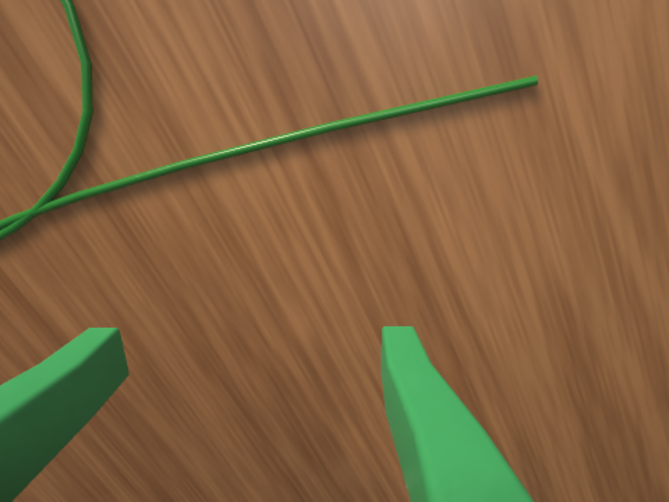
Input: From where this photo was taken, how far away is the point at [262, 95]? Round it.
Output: About 0.17 metres.
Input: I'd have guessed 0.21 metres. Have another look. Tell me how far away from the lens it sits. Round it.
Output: Roughly 0.17 metres.
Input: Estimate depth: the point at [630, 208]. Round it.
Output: 0.18 metres, roughly.
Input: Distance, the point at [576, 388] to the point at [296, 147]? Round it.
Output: approx 0.19 metres
